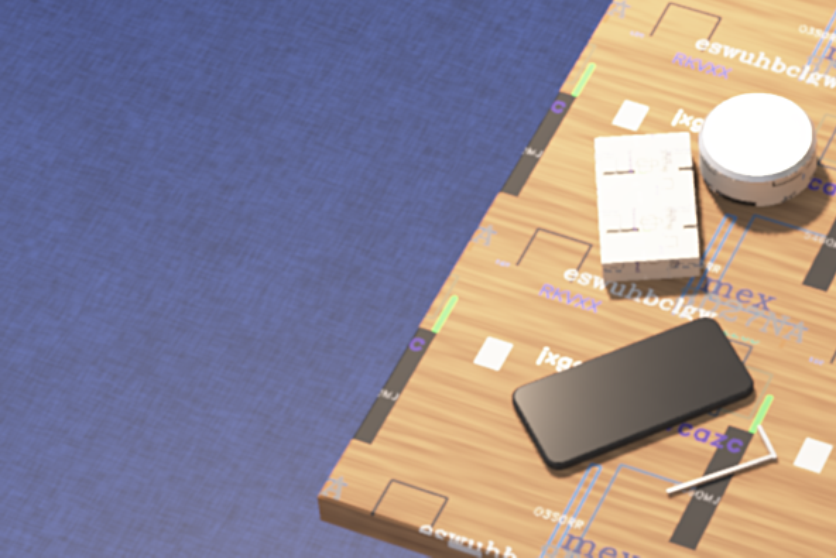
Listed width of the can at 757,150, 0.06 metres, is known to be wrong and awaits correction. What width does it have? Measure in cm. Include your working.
Depth: about 289.3 cm
Endpoints: (699, 150), (815, 150)
Span in the image = 815 - 699 = 116 px
Focal length: about 4040 px
Actual span = depth * span in the image / focal length = 289.3 * 116 / 4040 = 8.3 cm
